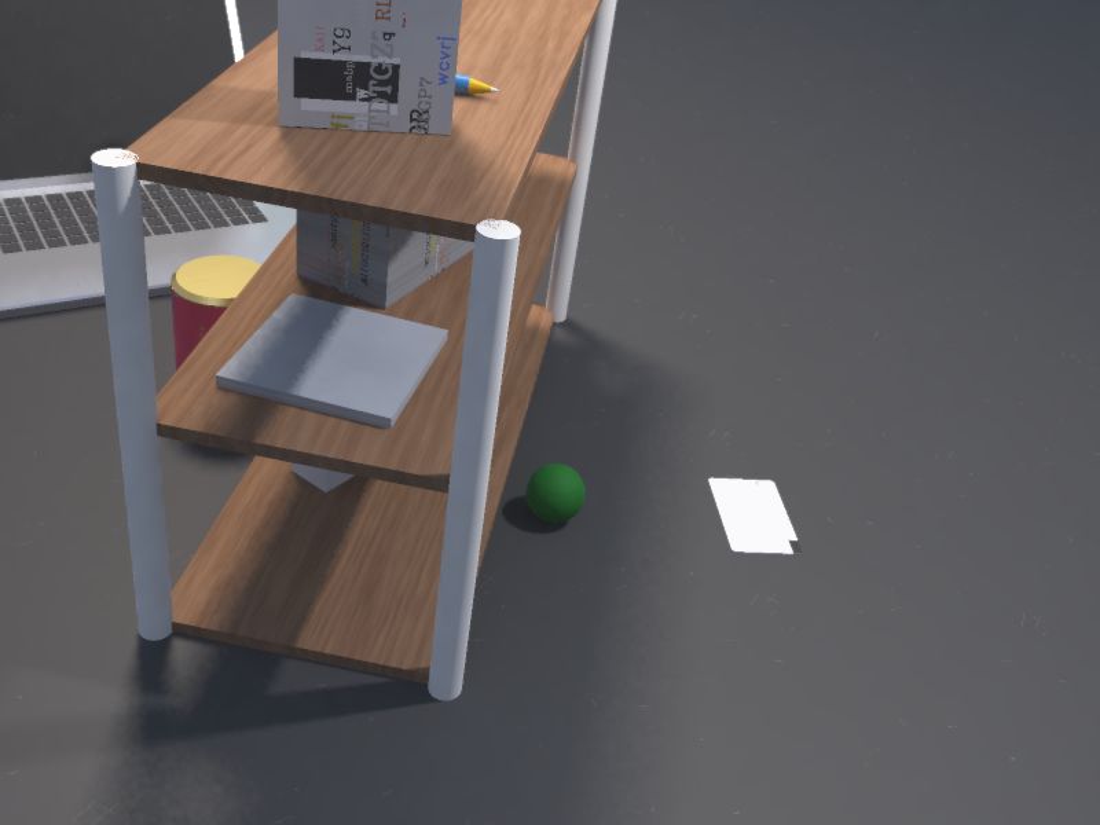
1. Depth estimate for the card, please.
34.3 inches
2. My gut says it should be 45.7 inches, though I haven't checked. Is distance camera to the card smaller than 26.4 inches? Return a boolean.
false
